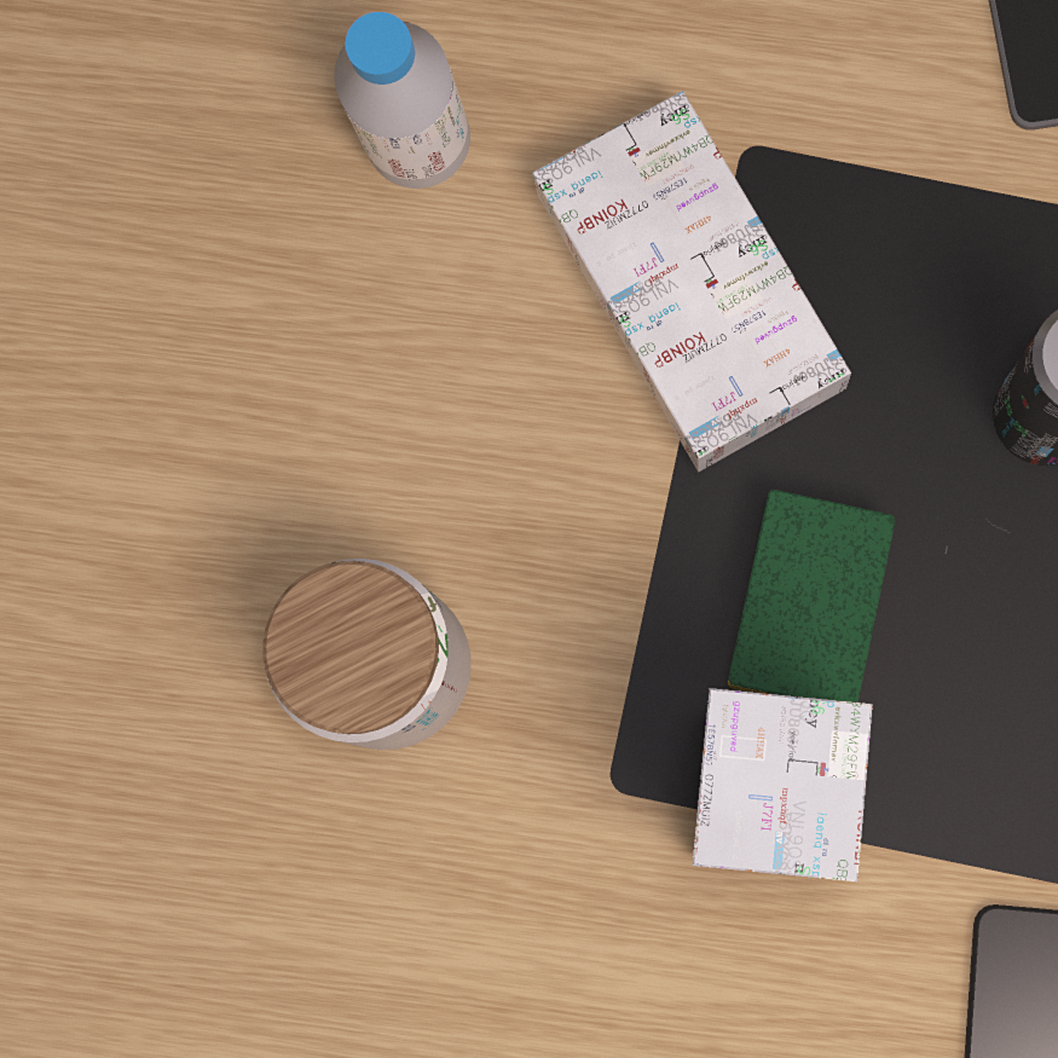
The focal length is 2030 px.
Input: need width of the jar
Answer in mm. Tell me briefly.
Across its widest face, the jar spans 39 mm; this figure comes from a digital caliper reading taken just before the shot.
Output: 39 mm wide.
